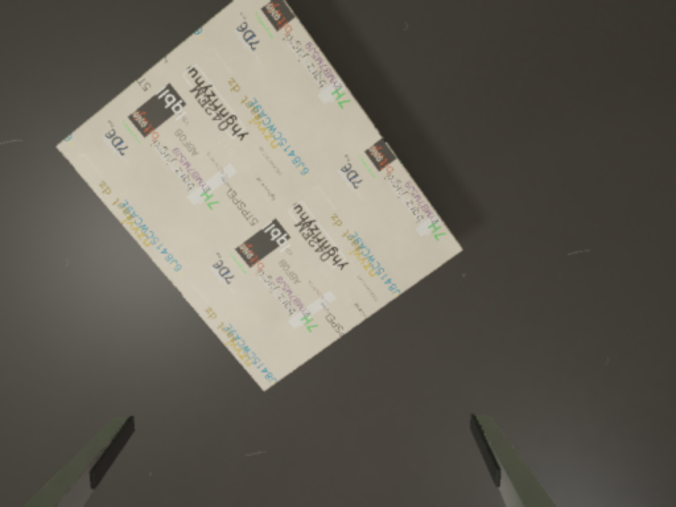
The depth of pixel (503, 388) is 46.2 cm.
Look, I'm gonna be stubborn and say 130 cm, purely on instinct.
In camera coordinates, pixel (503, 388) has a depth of 46.2 cm.
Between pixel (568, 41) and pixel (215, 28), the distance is 24.1 cm.
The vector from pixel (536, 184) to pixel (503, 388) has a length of 16.4 cm.
